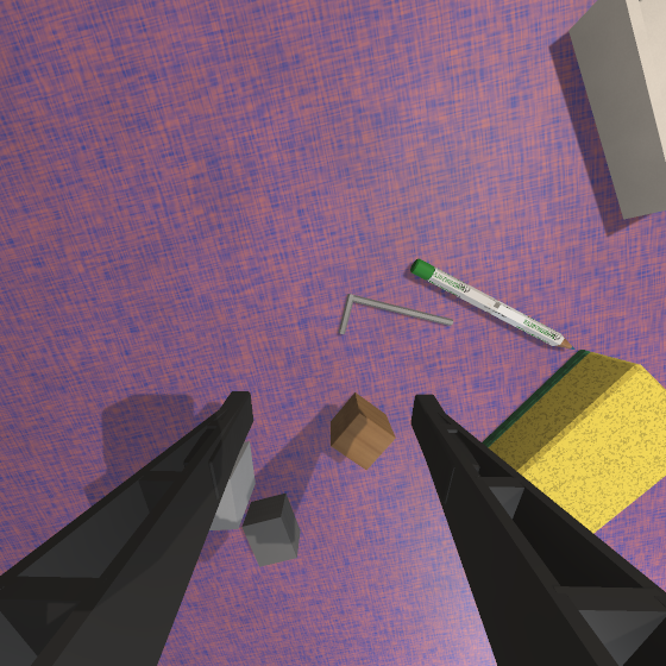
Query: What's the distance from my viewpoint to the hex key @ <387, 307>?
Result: 16.3 cm
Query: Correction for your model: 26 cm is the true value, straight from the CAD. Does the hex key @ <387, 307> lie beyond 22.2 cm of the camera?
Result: yes
